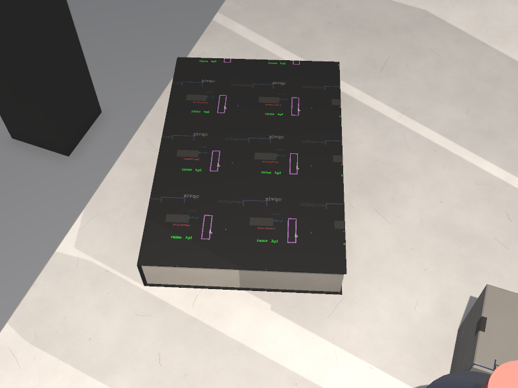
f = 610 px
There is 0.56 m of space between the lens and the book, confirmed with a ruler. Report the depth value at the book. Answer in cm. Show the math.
Distance from the camera = 56.0 cm (as stated)
Answer: 56.0 cm
